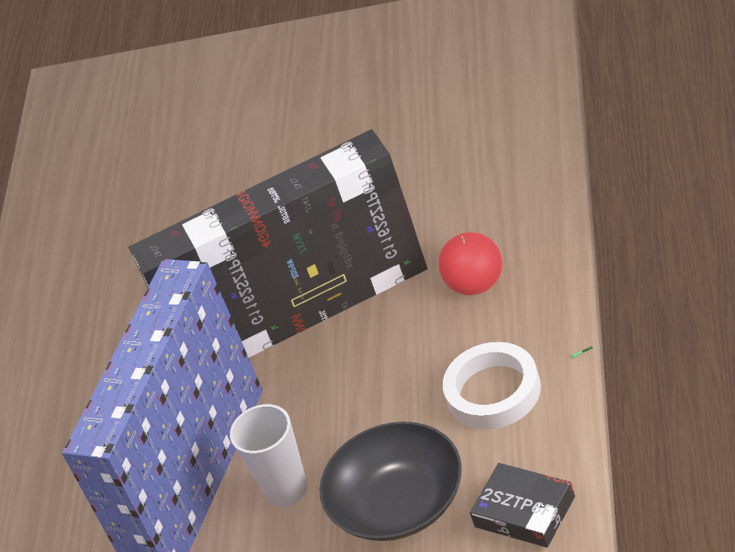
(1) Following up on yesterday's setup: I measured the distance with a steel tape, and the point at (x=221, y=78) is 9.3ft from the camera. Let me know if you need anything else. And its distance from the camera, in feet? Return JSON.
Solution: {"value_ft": 9.3}
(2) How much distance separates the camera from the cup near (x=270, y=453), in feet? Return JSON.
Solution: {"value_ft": 7.3}
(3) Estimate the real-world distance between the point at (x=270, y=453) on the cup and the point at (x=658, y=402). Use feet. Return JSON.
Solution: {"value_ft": 4.3}
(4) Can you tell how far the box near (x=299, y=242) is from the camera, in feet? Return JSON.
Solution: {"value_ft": 7.8}
